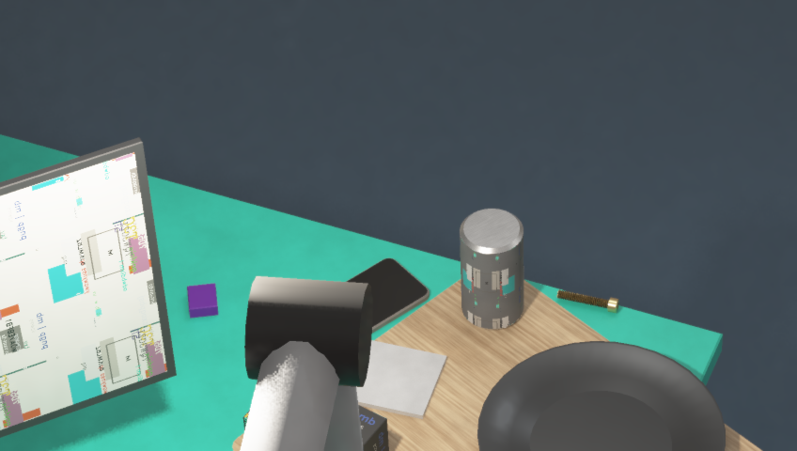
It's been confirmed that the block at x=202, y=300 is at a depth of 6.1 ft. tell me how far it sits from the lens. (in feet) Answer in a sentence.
No need to estimate: it's 6.1 ft.
